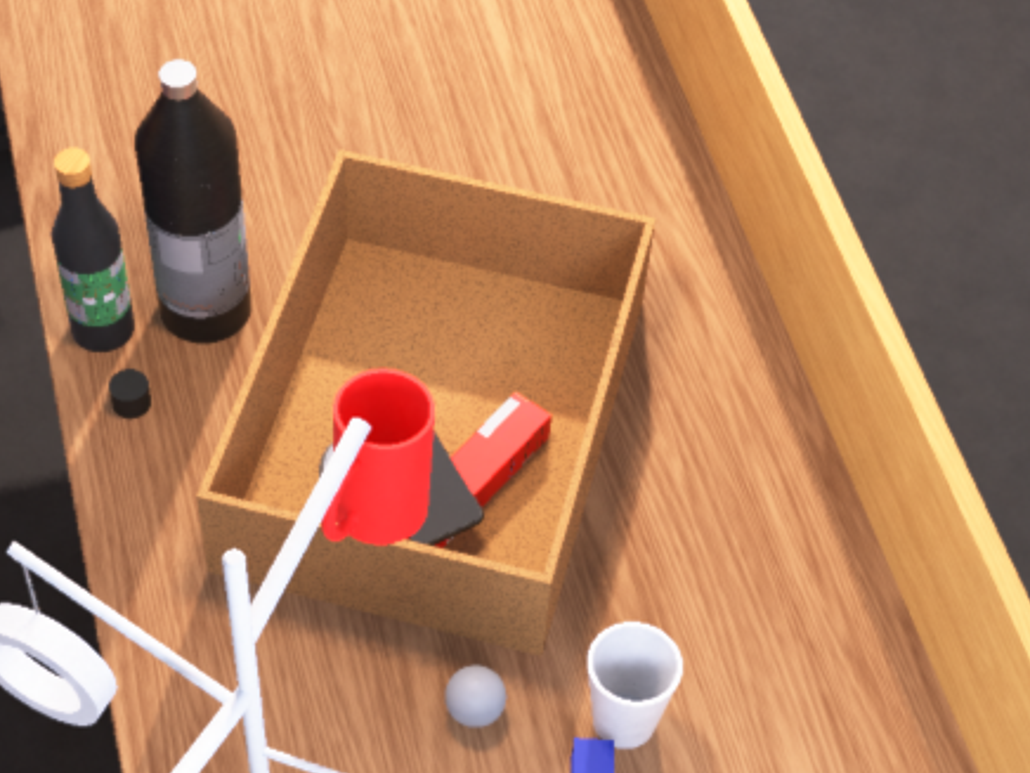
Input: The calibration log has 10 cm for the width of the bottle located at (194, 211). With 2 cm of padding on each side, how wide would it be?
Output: 14 cm.
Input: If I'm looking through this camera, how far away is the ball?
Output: 203 cm.
